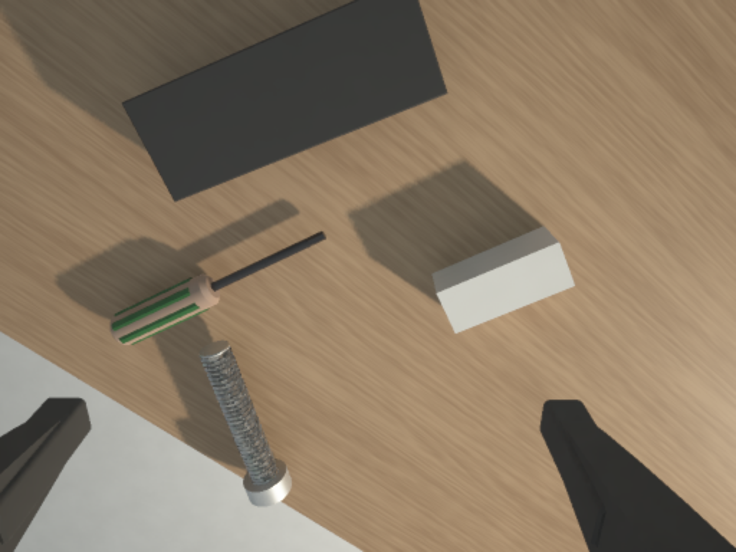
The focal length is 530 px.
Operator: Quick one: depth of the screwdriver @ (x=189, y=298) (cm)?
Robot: Approx. 31 cm
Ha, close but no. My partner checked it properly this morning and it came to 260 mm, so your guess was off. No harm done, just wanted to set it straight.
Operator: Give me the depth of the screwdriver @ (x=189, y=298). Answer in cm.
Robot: 26 cm
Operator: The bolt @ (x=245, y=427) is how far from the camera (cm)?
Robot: Approx. 28.5 cm
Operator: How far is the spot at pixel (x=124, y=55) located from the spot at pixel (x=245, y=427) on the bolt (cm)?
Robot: Approx. 19 cm
